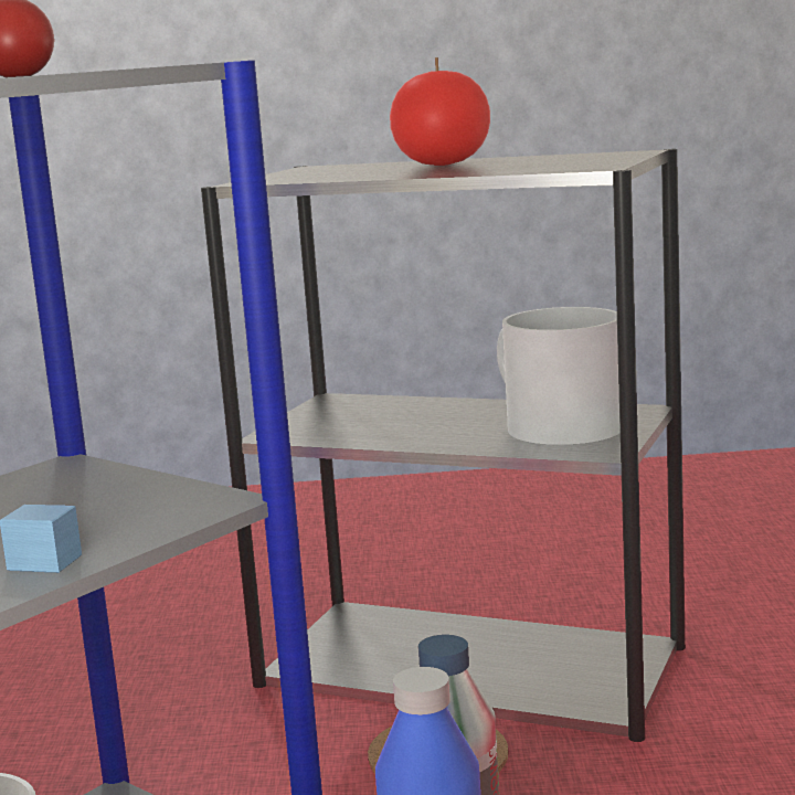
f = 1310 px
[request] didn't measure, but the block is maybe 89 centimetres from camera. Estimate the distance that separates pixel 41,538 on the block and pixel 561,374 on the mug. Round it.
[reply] 44 centimetres
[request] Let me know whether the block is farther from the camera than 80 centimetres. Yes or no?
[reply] no
